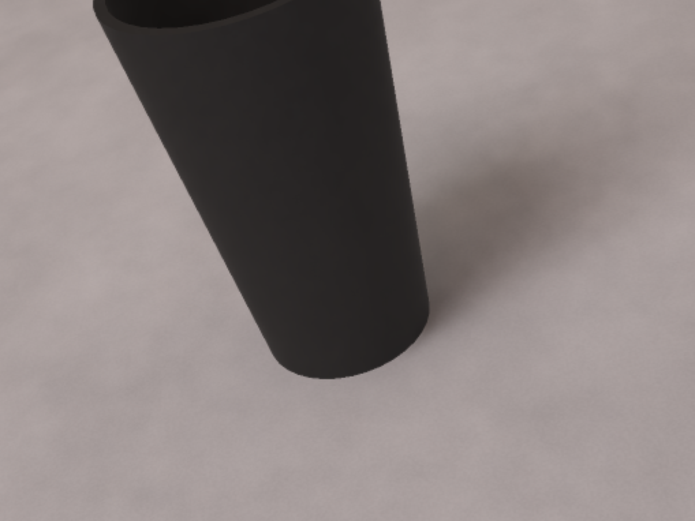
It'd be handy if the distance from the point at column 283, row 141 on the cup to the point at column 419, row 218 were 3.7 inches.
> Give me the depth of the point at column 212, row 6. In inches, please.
It's about 13.4 inches away.
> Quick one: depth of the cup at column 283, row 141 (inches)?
It's about 11.9 inches away.
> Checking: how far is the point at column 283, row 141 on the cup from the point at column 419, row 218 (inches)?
Around 4.3 inches, point to point.
